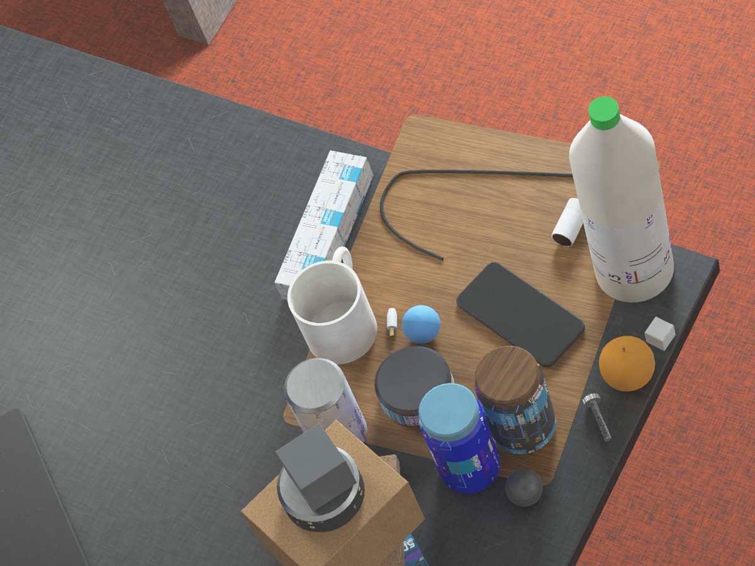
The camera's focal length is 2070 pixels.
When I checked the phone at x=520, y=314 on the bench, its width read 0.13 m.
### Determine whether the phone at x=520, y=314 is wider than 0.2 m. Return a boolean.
false

